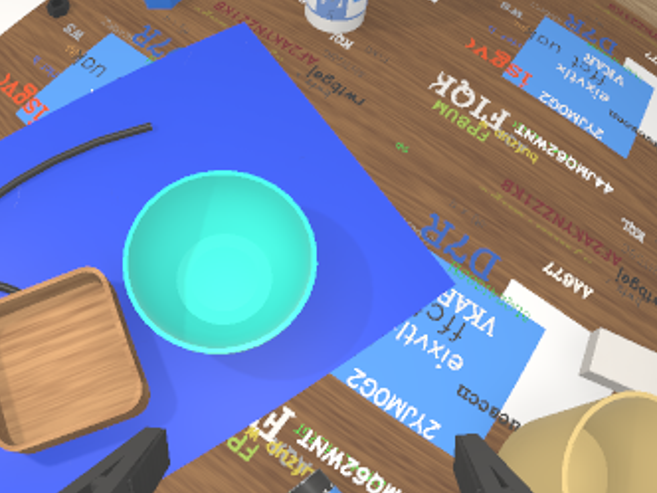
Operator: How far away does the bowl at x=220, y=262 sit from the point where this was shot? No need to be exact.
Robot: 37 cm
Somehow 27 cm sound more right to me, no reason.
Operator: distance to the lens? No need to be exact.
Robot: 37 cm
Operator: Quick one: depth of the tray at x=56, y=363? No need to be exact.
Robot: 33 cm
